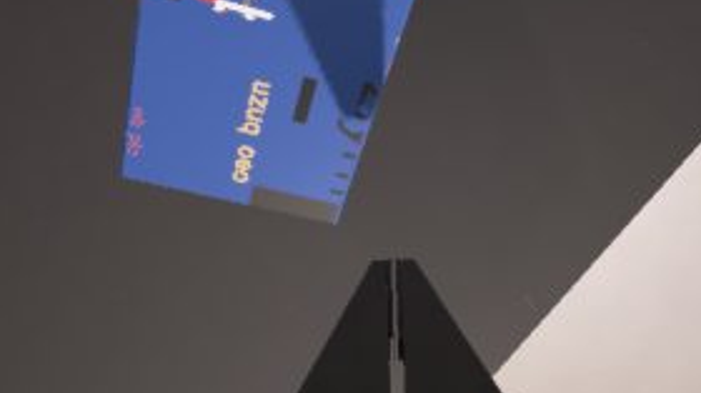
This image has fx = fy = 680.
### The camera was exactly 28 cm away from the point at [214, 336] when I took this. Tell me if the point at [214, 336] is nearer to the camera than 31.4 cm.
yes

